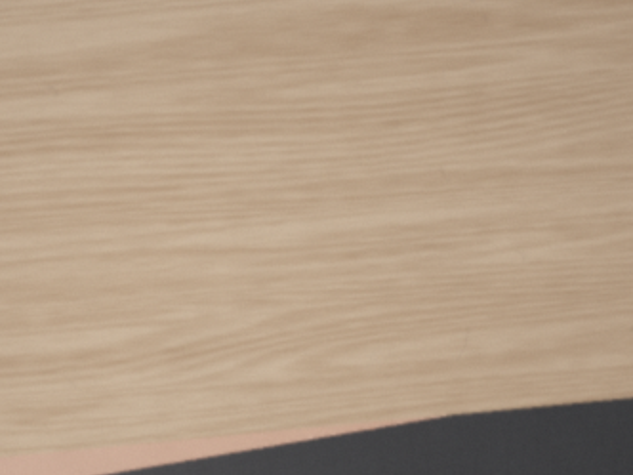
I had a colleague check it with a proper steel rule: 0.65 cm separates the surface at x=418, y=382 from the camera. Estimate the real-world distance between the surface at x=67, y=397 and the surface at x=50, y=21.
Approx. 13.7 cm

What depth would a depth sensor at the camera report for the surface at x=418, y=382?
It looks closer to 23.9 cm, so I'd double-check that 0.65 cm.

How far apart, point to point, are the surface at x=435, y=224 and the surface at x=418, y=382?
Approx. 6.6 cm

